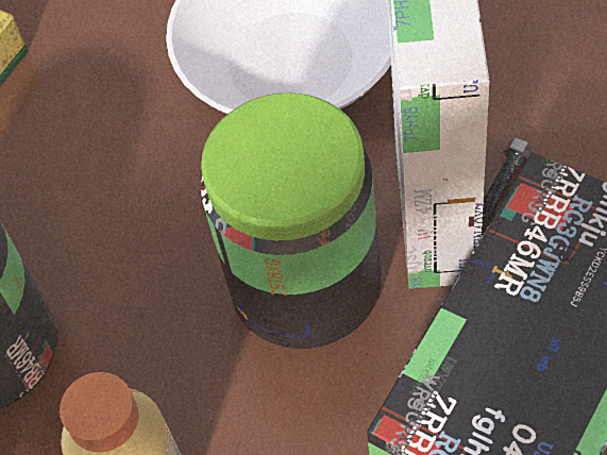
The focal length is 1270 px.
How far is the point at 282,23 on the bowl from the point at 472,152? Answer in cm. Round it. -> Roughly 23 centimetres
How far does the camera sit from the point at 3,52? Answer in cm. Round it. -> Roughly 73 centimetres
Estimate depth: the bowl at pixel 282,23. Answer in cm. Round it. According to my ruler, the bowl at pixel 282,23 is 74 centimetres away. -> 74 centimetres
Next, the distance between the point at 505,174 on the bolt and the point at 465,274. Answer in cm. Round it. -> Roughly 11 centimetres
